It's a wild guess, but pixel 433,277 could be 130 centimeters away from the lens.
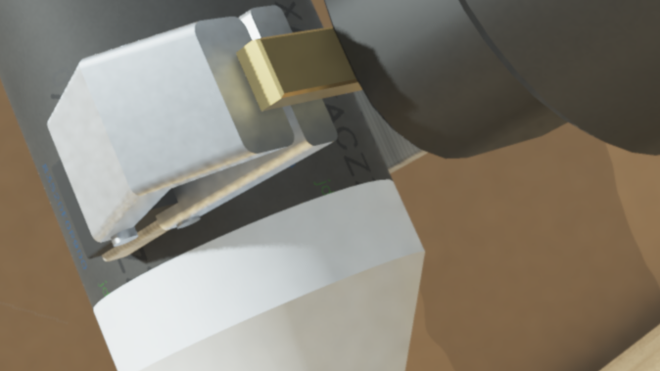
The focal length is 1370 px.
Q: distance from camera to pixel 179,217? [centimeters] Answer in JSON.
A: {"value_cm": 24.1}
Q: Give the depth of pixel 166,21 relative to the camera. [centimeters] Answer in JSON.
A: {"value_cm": 26.6}
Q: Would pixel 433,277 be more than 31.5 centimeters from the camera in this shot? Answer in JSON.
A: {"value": true}
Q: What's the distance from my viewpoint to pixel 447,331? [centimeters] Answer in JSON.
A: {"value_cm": 50}
